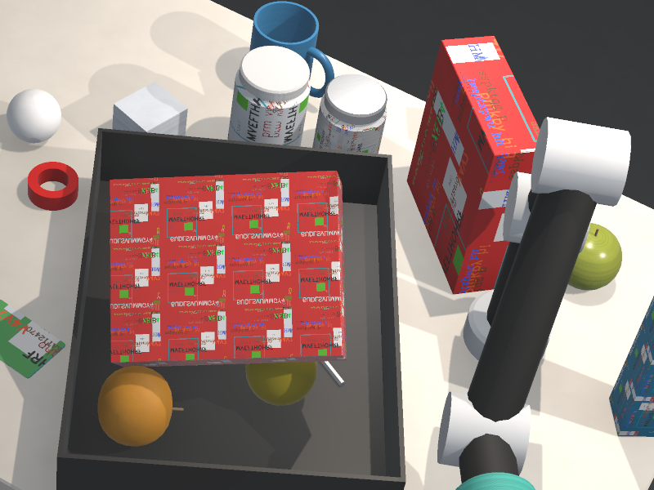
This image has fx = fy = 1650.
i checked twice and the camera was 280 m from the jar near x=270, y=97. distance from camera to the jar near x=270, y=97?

It looks closer to 1.67 m, so I'd double-check that 280 m.

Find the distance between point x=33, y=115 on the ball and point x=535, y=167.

0.58 m

